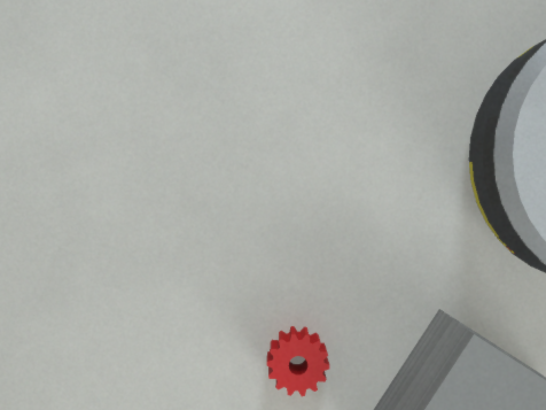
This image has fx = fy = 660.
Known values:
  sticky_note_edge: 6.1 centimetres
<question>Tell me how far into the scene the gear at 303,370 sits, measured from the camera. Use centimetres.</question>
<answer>Approx. 21.6 centimetres</answer>
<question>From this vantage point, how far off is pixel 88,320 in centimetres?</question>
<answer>Approx. 22.6 centimetres</answer>
